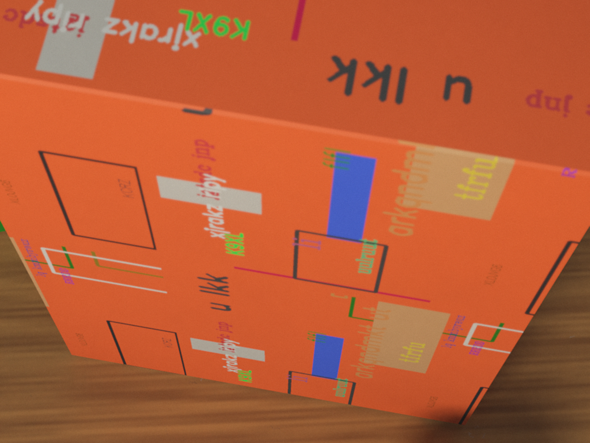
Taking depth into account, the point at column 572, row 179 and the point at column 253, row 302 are 14cm apart.
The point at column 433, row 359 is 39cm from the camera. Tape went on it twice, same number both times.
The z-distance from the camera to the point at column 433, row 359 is 39cm.
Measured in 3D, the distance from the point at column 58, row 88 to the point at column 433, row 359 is 18cm.
